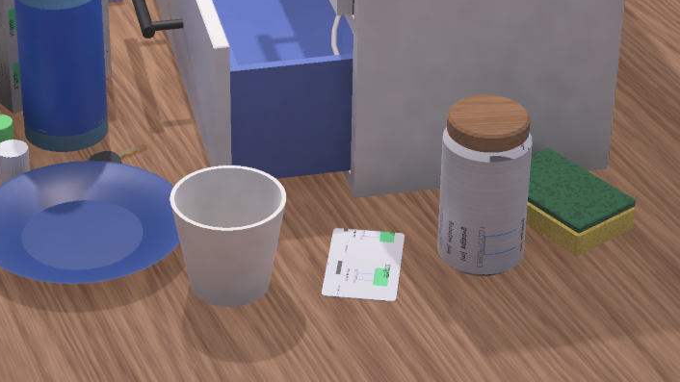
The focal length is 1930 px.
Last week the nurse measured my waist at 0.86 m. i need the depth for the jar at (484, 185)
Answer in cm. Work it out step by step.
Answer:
True size ≈ 6.2 cm
Opposite edges: (440, 183), (527, 187)
Size in the image = √((527 - 440)² + (187 - 183)²) = 87 px
Depth = focal length · true size / size in the image = 1930 · 6.2 / 87 = 137.5 cm
